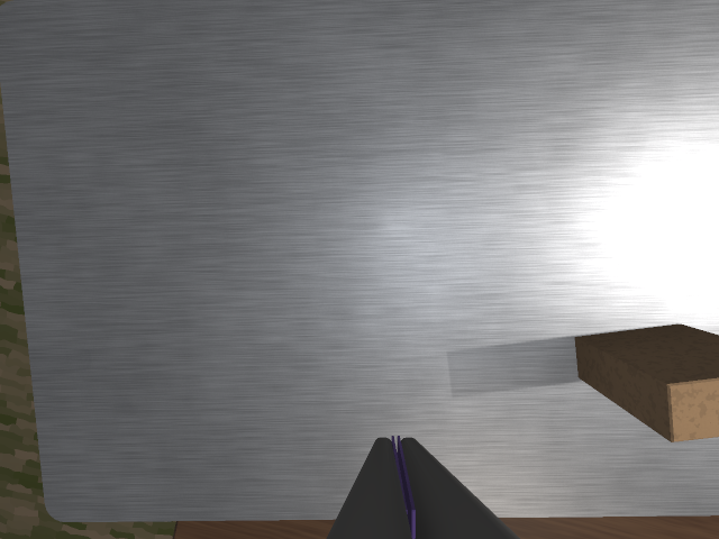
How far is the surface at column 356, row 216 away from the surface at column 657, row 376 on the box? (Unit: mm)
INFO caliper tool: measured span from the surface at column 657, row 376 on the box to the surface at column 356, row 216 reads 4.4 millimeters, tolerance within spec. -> 4.4 millimeters can't be right. It looks like about 174 millimeters.
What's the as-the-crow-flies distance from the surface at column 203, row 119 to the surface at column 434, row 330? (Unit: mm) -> 194 millimeters
